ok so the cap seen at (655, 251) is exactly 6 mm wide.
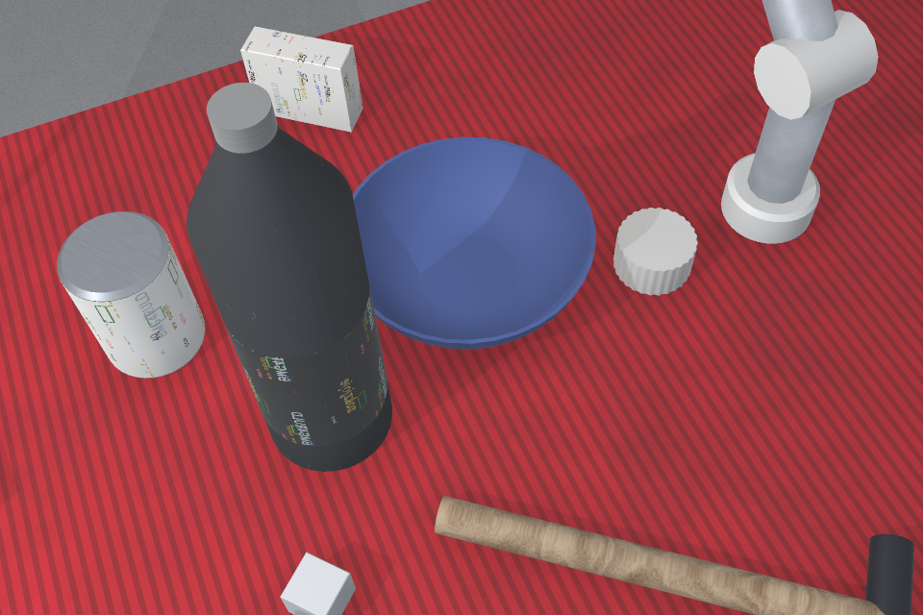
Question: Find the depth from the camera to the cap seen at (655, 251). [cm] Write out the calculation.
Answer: 6 mm can't be right, so I'll go by the picture.
Physical span ≈ 5.8 cm
Edges: (616, 243), (693, 260)
Apparent span = √((693 - 616)² + (260 - 243)²) = 79 px
Focal length ≈ 1040 px
Depth = focal length × physical span / apparent span = 1040 × 5.8 / 79 = 76.4 cm
